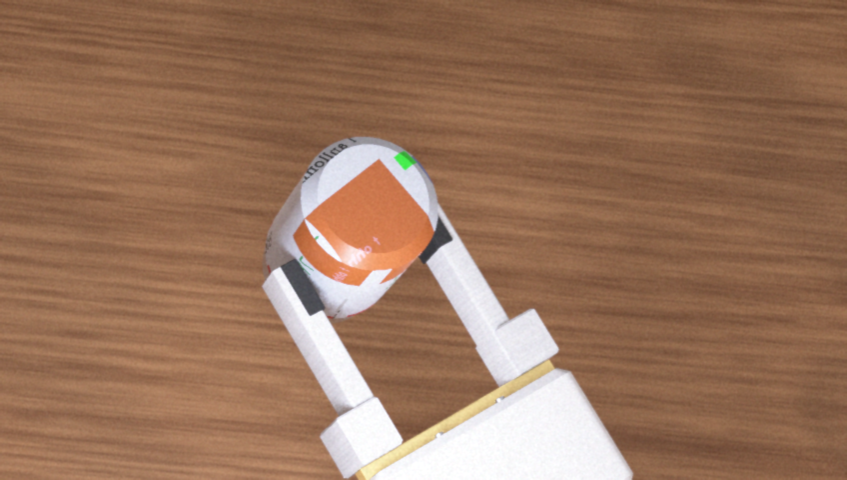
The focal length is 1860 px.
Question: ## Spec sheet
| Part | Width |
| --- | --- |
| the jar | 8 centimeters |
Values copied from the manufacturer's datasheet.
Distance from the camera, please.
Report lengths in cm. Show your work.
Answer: Real size = 8.0 cm (given)
Opposite edges: (295, 188), (409, 264)
Apparent size = sqrt((409 - 295)^2 + (264 - 188)^2) = 137 px
Distance = focal length * real size / apparent size = 1860 * 8.0 / 137 = 108.6 cm
